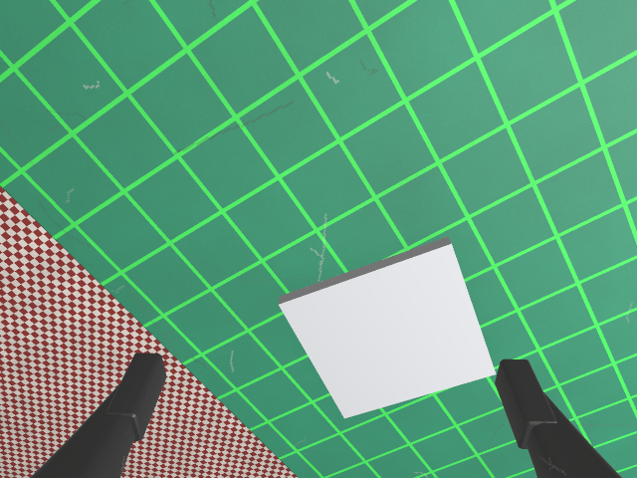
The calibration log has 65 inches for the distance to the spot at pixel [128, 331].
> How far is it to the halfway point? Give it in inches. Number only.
32.5
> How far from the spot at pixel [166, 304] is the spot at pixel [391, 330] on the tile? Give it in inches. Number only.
4.7
